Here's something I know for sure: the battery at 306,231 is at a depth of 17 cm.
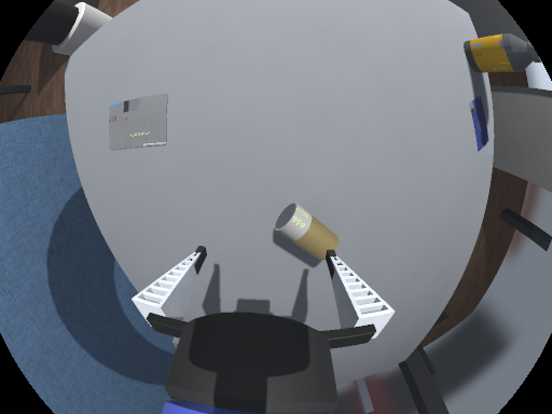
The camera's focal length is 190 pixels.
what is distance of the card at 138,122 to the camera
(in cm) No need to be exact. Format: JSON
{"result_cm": 15}

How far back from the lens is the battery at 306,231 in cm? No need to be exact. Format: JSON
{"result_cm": 17}

